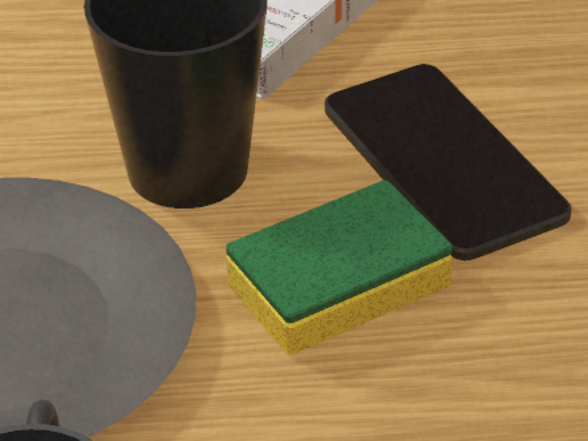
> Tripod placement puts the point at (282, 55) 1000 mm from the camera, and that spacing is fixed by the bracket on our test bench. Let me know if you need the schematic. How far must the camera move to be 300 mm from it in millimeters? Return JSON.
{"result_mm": 700}
